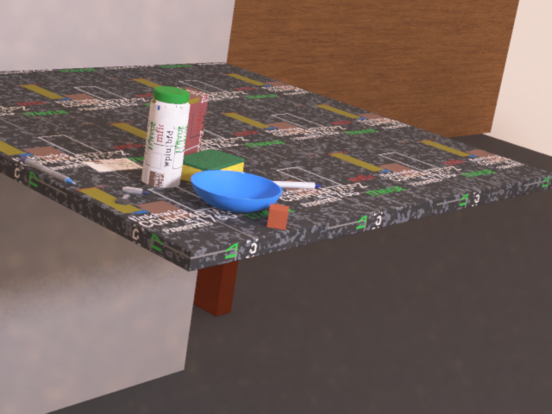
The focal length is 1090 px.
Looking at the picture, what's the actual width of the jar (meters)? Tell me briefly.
0.06 m
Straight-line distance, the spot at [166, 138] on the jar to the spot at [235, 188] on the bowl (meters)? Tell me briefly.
approx 0.14 m
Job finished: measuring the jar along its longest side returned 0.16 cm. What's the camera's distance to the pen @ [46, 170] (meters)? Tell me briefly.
About 1.67 m.
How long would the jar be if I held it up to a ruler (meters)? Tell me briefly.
Roughly 0.16 m. The 0.16 cm figure must have the wrong number or unit.
